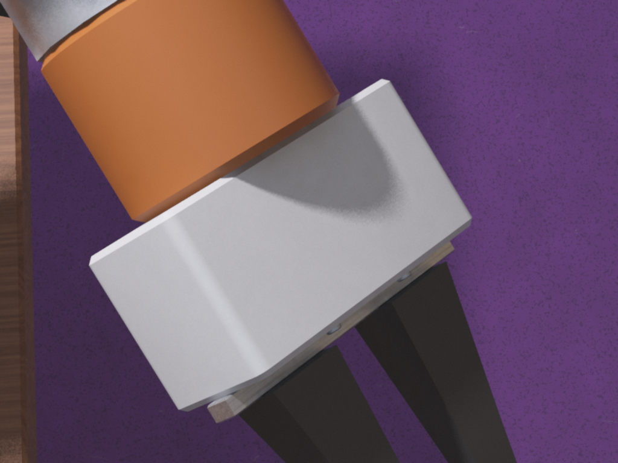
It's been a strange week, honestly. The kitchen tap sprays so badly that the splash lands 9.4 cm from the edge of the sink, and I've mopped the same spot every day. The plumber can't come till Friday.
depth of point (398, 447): 128.6 cm.
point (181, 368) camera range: 49.3 cm.
